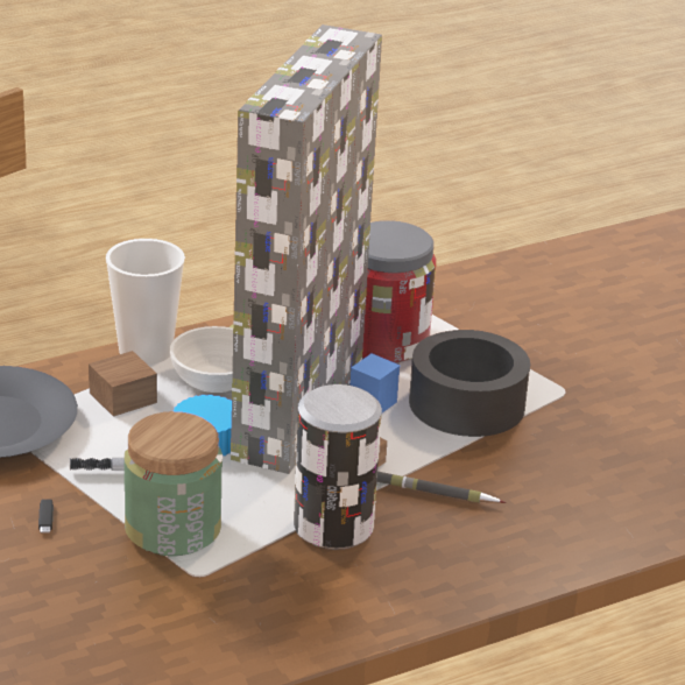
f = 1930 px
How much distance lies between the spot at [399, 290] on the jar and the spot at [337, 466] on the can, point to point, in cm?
30
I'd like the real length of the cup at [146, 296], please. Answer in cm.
11
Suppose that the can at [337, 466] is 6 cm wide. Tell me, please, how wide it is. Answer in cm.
6
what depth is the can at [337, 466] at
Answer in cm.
143
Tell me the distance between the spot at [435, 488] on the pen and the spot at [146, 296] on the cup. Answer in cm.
31
